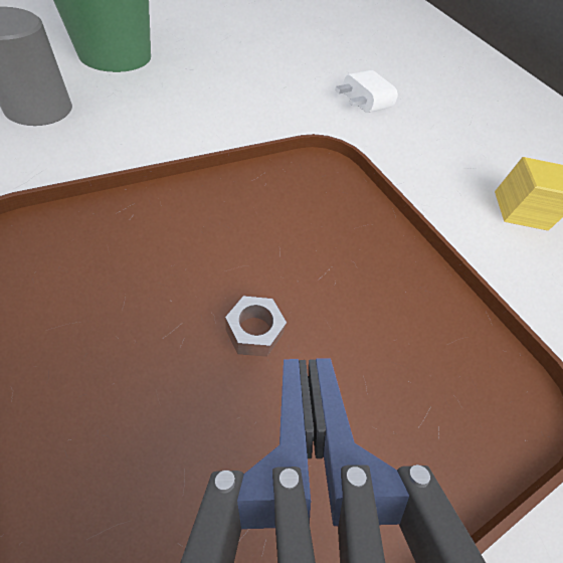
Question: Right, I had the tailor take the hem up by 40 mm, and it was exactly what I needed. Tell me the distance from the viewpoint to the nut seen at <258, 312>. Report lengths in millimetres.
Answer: 183

